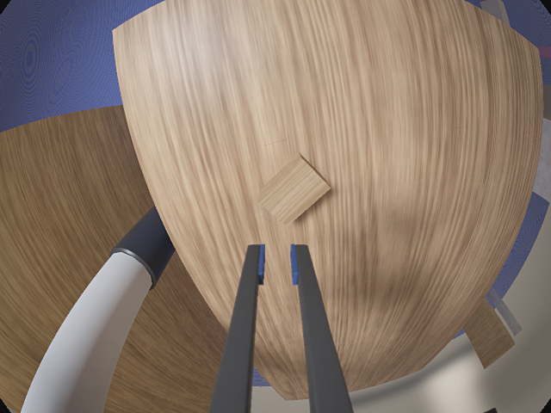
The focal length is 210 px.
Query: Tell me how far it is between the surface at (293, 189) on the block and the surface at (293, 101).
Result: They're about 83 mm apart.
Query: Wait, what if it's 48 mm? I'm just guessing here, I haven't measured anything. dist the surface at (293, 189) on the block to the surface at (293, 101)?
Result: That's roughly 83 mm.
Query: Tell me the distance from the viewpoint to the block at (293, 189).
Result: It's roughly 189 mm from the lens.
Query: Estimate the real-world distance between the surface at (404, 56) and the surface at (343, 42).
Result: 69 mm
